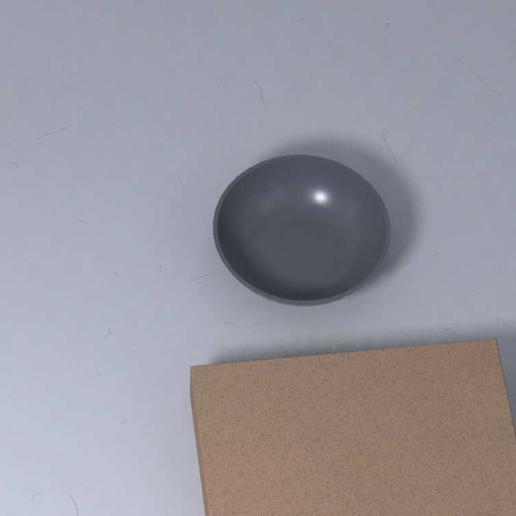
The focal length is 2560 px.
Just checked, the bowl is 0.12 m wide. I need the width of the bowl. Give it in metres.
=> 0.12 m.
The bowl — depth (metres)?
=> About 1.77 m.
